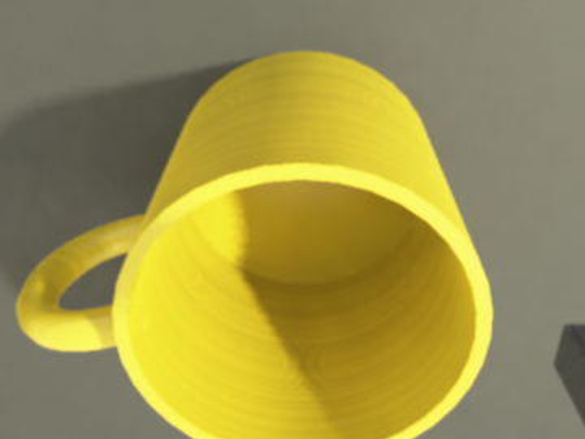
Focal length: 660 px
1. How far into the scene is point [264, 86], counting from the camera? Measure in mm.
approximately 169 millimeters
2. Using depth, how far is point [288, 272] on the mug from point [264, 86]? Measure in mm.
approximately 77 millimeters
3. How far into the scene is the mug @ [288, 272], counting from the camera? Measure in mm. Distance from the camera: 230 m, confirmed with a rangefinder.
That 230 m doesn't fit this picture. I'd estimate 226 millimeters.
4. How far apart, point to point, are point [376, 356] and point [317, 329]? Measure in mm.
approximately 26 millimeters
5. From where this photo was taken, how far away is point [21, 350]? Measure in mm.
approximately 250 millimeters
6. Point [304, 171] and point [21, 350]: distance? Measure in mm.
approximately 174 millimeters
